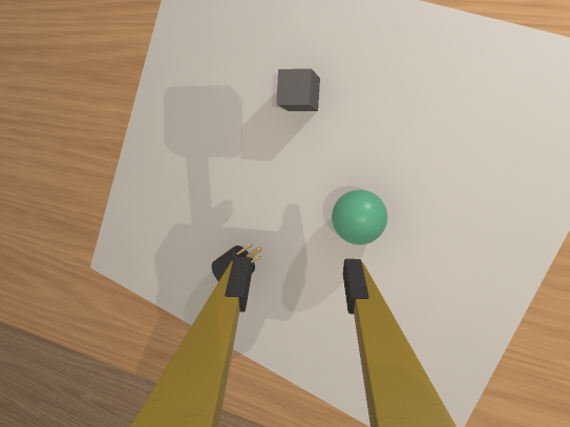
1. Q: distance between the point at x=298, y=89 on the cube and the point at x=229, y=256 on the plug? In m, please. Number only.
0.15
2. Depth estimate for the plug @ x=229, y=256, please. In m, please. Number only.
0.319
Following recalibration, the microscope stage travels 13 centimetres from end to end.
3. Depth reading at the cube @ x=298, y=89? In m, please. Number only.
0.284
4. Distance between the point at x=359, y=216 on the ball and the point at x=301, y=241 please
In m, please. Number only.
0.076
